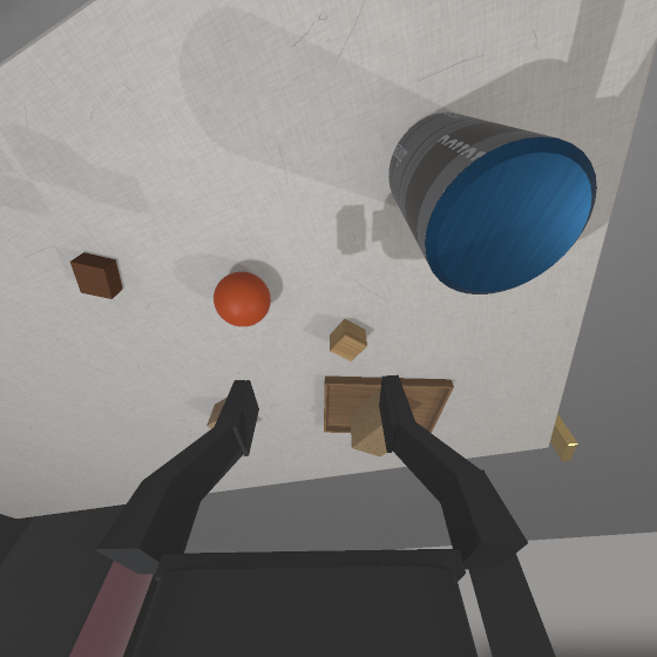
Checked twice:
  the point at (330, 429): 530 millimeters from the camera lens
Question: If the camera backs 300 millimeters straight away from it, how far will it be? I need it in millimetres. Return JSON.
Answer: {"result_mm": 830}

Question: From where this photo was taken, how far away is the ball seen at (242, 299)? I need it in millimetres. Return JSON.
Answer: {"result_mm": 289}

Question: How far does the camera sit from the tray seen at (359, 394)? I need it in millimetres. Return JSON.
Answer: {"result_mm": 472}

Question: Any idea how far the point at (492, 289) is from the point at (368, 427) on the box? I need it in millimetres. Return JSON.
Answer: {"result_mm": 329}

